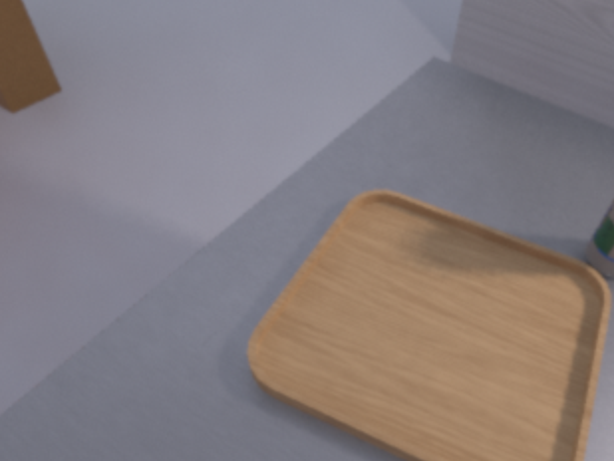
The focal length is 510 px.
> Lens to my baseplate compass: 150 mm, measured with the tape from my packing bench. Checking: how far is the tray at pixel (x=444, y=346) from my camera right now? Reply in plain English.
The depth is 412 mm.
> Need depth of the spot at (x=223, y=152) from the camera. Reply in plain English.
Estimated at 1990 mm.
